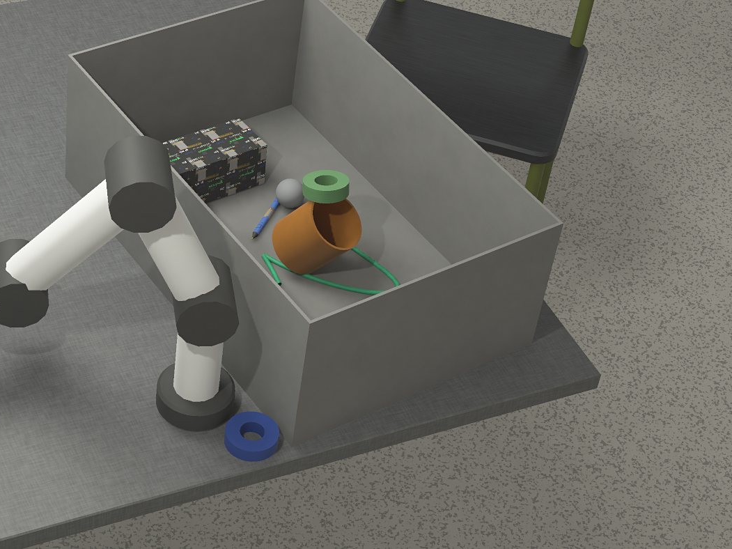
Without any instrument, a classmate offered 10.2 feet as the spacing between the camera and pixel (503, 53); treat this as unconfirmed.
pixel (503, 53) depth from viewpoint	12.2 feet.
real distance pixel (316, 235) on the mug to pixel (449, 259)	0.8 feet.
